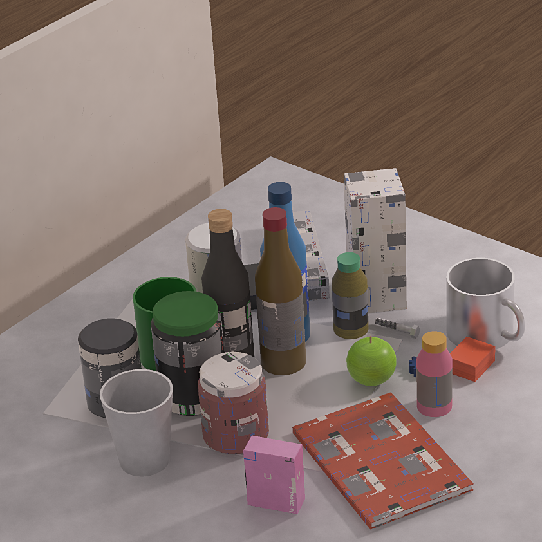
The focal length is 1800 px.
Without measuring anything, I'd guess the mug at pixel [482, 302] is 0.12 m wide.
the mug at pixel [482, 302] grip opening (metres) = 0.09
